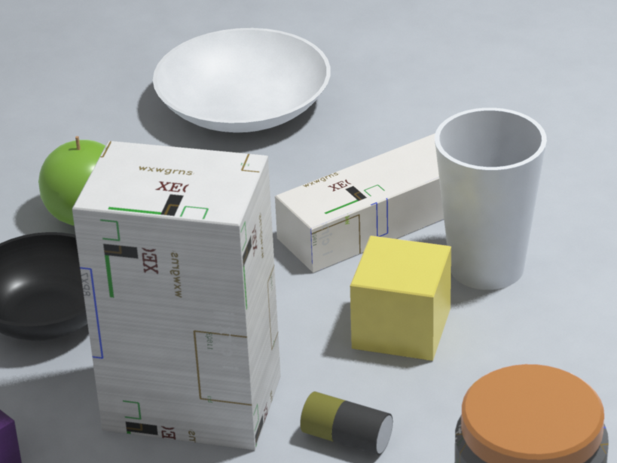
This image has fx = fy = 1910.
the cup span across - 0.2ft
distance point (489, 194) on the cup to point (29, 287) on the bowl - 1ft
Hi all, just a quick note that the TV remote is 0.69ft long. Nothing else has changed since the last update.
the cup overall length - 0.4ft
